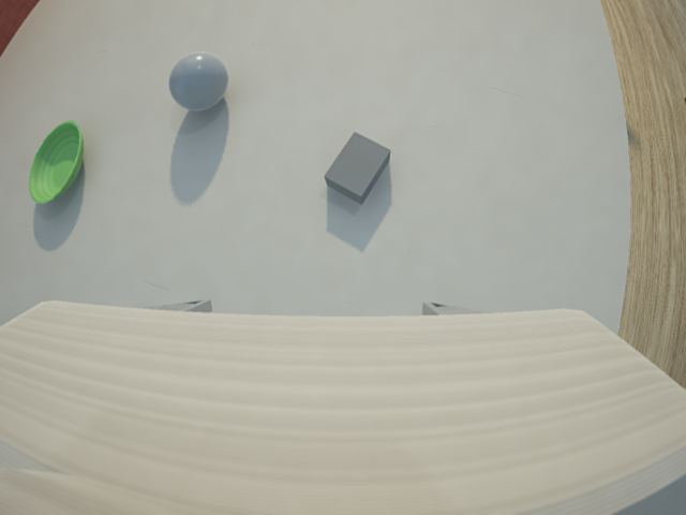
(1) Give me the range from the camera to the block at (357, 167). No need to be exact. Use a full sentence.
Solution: The distance from the camera to the block at (357, 167) is 9 inches.
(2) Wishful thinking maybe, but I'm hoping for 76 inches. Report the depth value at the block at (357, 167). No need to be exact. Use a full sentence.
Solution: The range from the camera to the block at (357, 167) is 9 inches.
